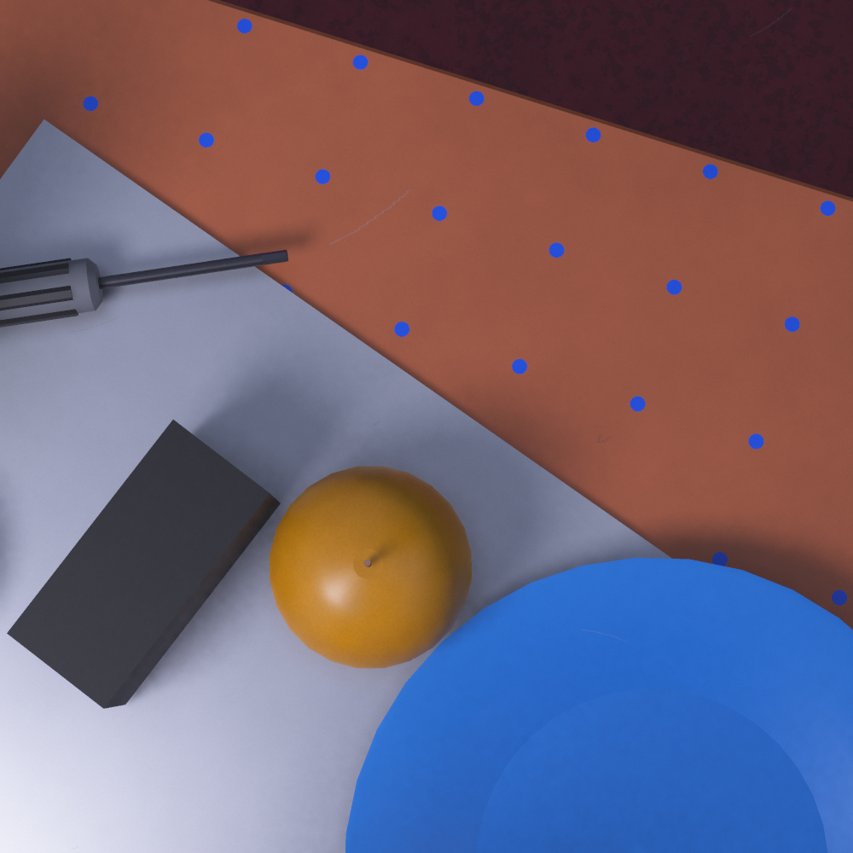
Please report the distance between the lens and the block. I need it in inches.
33.4 inches
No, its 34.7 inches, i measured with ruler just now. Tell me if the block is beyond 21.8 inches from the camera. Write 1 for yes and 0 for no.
1
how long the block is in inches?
4.1 inches
